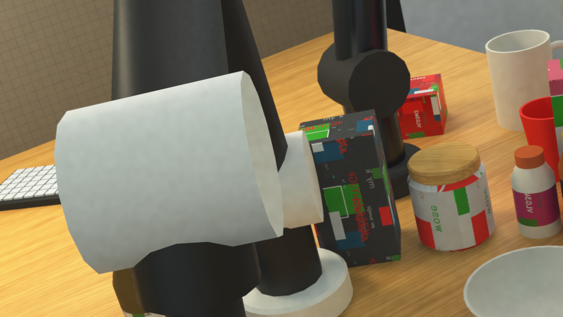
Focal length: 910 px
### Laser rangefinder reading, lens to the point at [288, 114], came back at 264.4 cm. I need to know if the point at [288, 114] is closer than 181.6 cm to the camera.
No.

